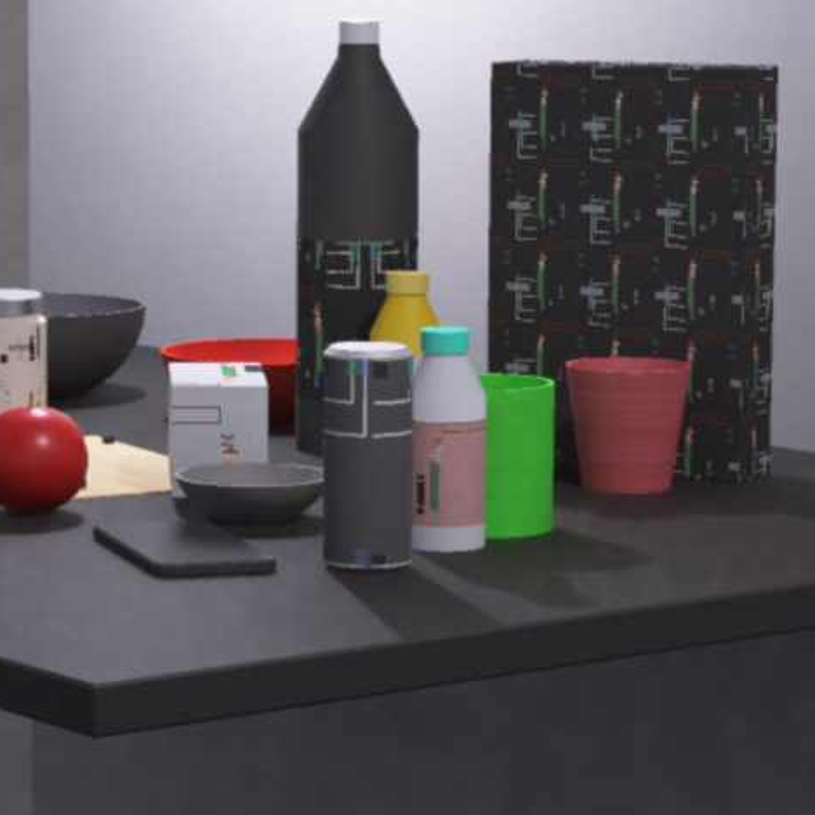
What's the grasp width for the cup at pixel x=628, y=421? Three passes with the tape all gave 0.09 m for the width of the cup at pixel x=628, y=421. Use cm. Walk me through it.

Real span = 9.0 cm (as stated)
Answer: 9.0 cm
